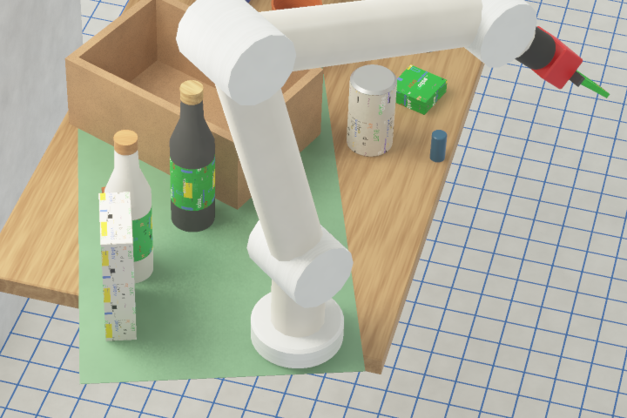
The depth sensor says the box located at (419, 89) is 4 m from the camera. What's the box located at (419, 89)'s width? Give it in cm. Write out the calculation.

Distance from the camera = 400.0 cm (your figure)
Opposite edges: (397, 81), (439, 98)
Apparent size = √((439 − 397)² + (98 − 81)²) = 45 px
Focal length ≈ 2090 px
Actual size = distance from the camera × apparent size / focal length = 400.0 × 45 / 2090 = 8.6 cm
